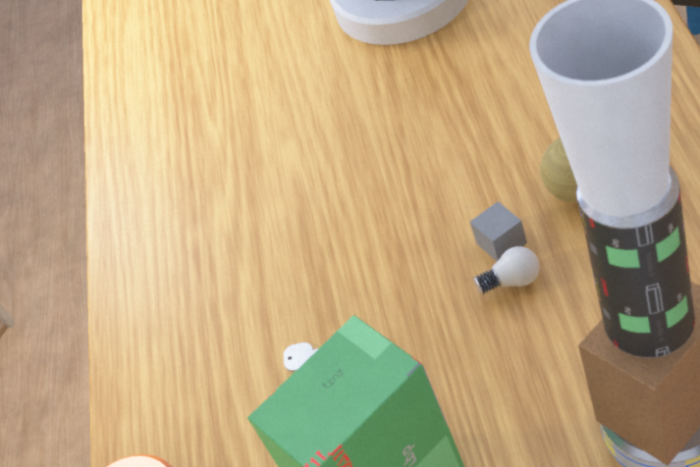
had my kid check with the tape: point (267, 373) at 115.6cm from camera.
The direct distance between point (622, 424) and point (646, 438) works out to 2.2cm.
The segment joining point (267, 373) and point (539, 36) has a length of 55.4cm.
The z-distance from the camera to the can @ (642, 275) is 80.1cm.
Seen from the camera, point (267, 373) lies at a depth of 115.6cm.
